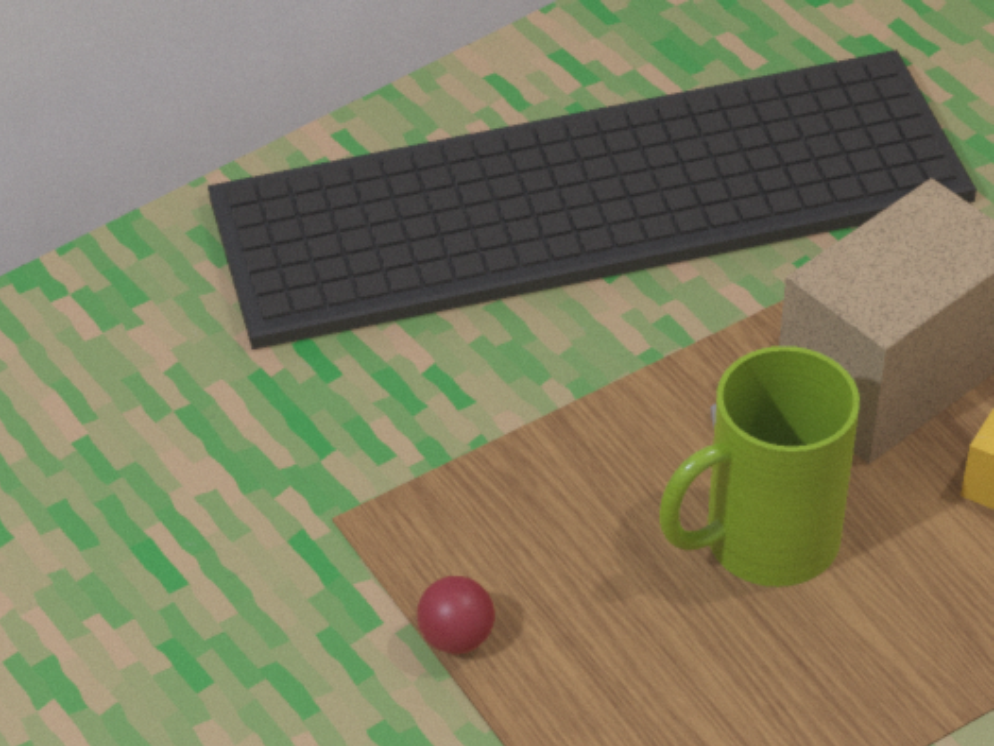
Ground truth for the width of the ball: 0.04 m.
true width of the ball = 0.04 m
